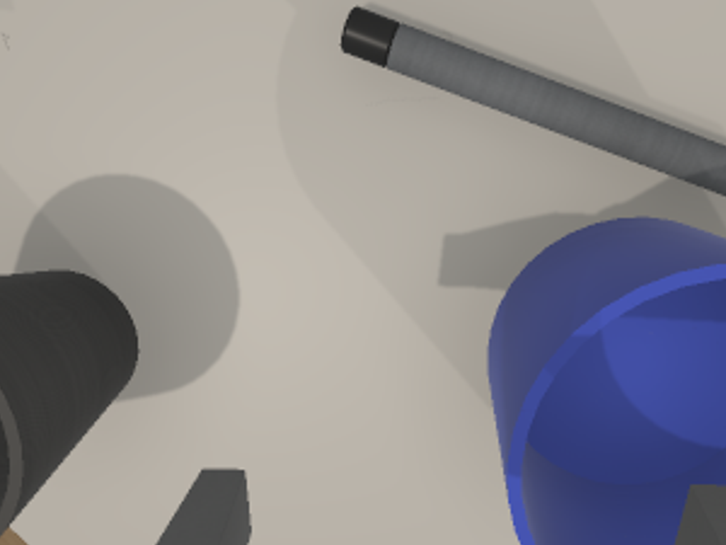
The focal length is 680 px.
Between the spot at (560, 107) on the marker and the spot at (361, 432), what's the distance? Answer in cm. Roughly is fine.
12 centimeters
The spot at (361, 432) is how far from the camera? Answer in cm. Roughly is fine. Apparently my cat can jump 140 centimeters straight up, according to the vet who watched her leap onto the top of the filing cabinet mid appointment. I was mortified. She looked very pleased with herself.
23 centimeters
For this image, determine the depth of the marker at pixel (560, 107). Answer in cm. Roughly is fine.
19 centimeters
